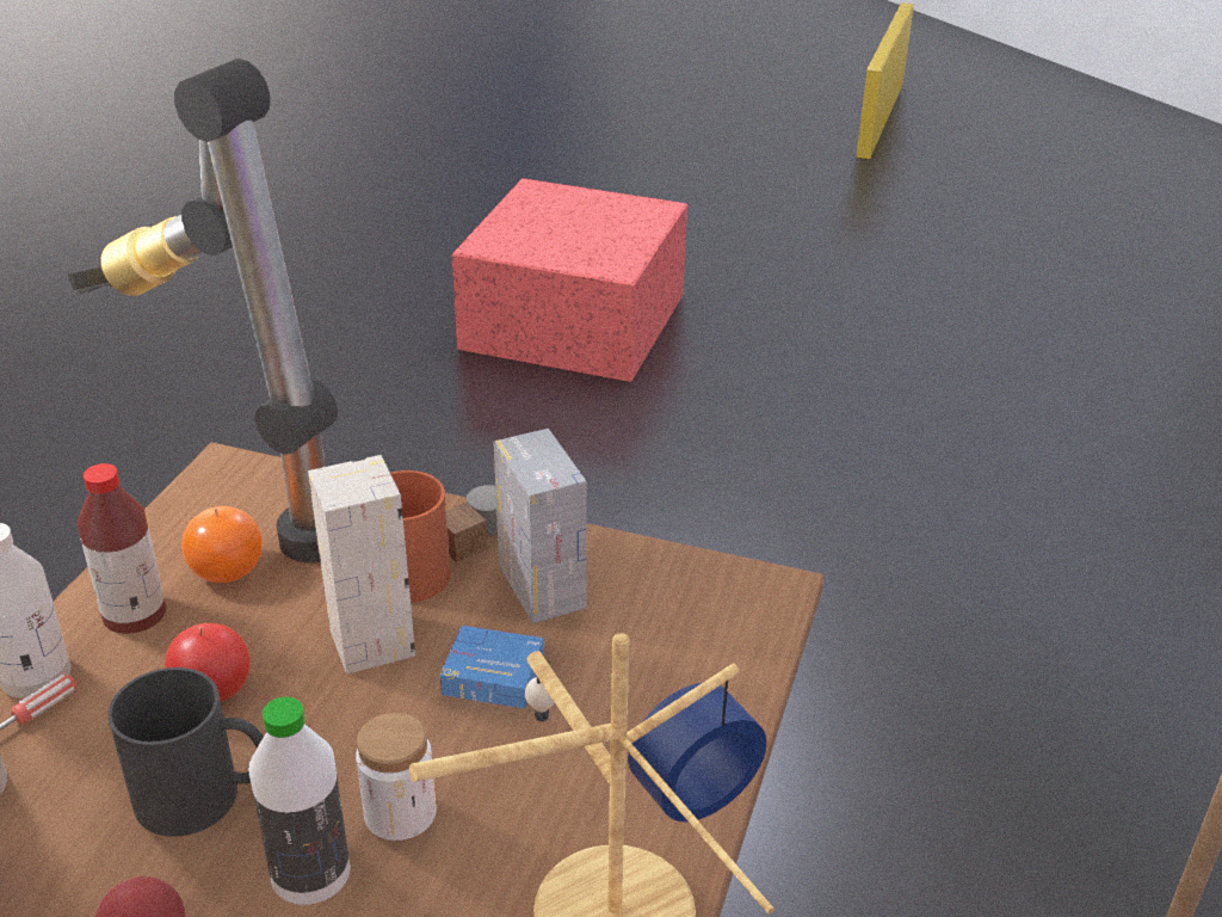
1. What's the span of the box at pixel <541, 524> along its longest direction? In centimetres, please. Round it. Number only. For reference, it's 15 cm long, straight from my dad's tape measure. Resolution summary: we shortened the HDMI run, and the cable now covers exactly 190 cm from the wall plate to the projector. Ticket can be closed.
15
